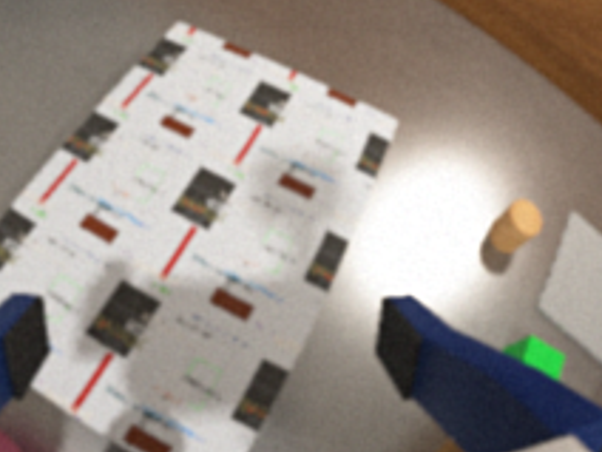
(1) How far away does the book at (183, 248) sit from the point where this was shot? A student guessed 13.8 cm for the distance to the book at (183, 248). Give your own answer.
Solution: Approximately 23.2 cm.
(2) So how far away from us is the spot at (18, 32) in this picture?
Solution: That's 29.8 cm.
